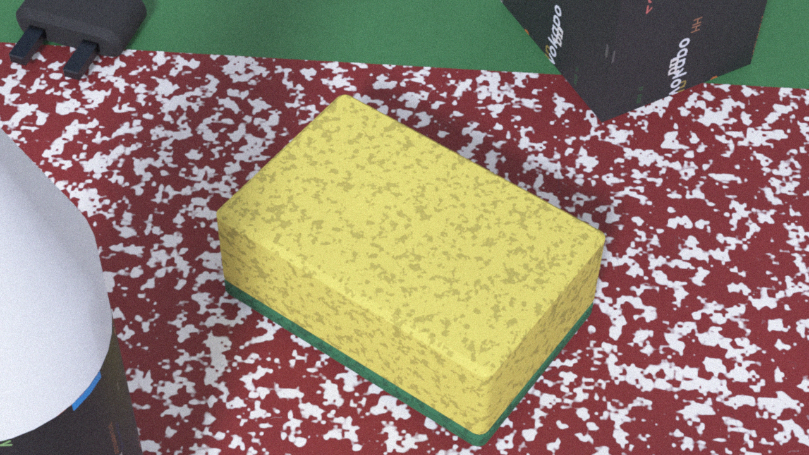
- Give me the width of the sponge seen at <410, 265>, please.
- 3 in
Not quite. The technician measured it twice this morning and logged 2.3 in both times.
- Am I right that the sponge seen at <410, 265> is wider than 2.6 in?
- No
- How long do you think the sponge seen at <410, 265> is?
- 3.3 in
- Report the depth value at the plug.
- 17.2 in
